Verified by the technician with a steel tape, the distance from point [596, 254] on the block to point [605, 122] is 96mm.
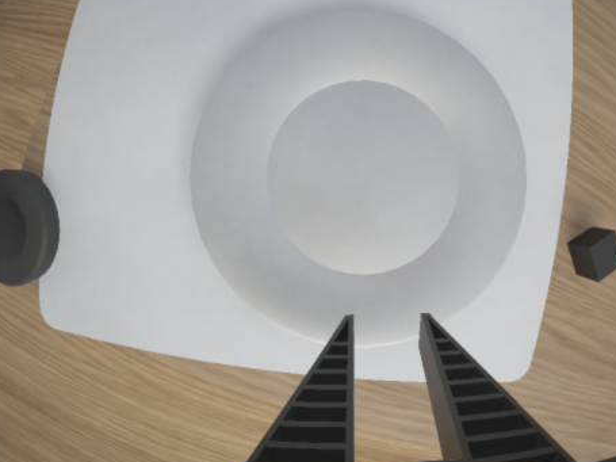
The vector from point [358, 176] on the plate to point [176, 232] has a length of 106mm.
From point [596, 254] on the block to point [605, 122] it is 96mm.
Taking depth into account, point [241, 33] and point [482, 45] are 143mm apart.
